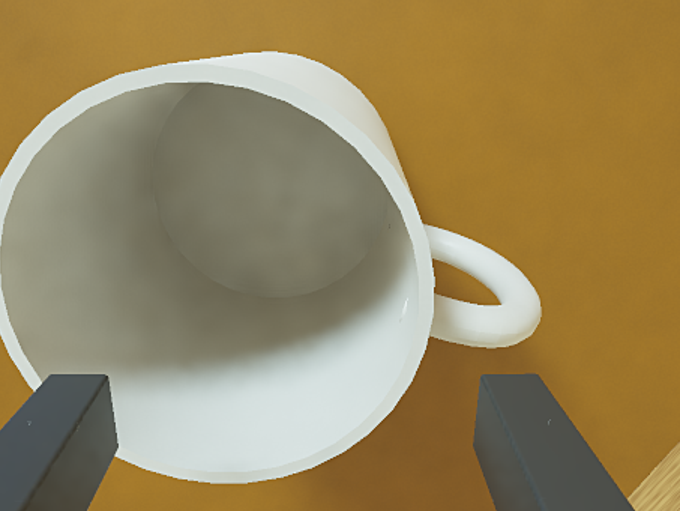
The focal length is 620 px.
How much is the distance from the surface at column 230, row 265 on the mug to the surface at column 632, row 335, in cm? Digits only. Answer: 15.7
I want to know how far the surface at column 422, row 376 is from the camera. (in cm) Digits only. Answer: 24.8
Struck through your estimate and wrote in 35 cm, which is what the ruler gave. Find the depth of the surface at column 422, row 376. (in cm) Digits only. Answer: 35
